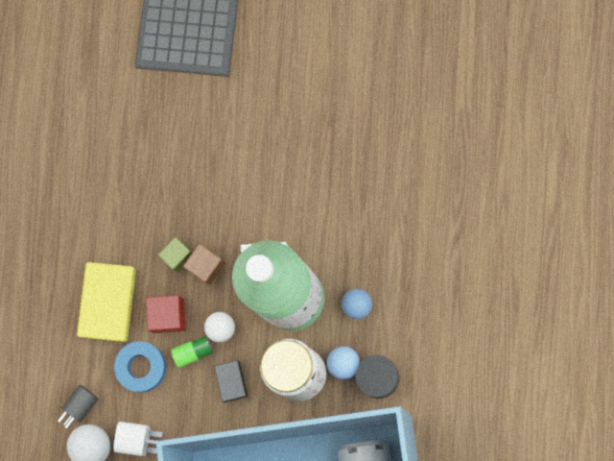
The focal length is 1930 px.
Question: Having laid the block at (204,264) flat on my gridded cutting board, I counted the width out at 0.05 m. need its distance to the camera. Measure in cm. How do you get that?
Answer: True size = 5.0 cm, as given
Opposite edges: (191, 255), (217, 273)
Apparent size = √((217 − 191)² + (273 − 255)²) = 32 px
Depth = focal length × true size / apparent size = 1930 × 5.0 / 32 = 301.6 cm
